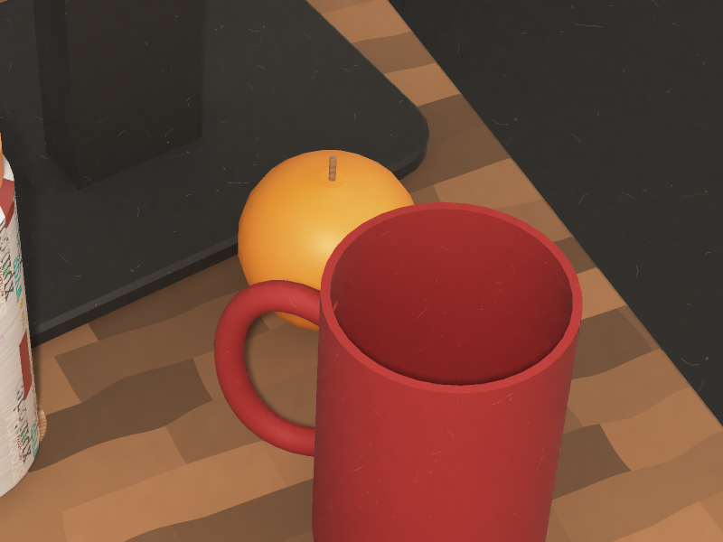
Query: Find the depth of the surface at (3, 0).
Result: 939 millimeters
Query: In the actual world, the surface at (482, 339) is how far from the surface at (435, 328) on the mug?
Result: 16 millimeters
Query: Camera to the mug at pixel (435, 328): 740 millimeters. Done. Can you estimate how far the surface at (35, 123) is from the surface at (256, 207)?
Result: 127 millimeters
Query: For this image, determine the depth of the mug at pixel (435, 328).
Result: 740 millimeters
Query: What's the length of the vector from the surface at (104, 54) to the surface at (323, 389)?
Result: 185 millimeters
